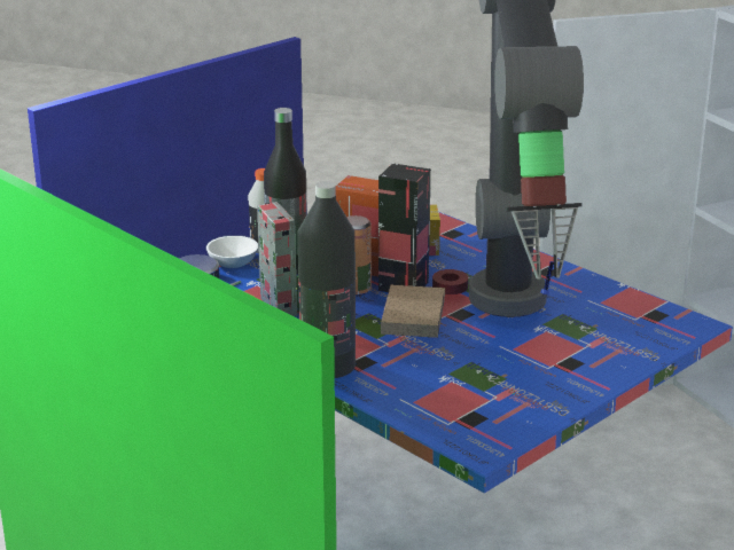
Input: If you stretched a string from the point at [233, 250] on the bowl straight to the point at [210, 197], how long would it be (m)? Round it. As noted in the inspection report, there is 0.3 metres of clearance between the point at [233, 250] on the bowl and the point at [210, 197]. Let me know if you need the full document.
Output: 0.3
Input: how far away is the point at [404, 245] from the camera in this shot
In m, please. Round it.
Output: 2.1
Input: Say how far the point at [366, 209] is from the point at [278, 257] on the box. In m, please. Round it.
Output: 0.2
